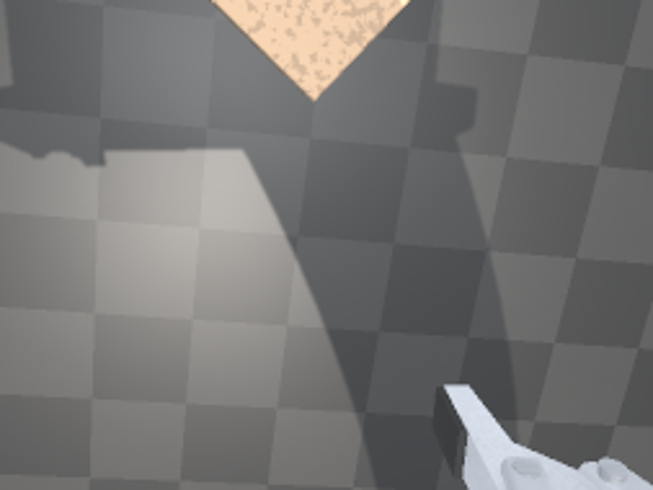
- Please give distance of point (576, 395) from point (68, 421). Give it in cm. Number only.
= 26
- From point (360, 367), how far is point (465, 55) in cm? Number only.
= 15
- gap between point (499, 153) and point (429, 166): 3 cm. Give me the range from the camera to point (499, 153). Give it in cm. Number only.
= 25
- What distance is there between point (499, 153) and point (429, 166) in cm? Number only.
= 3
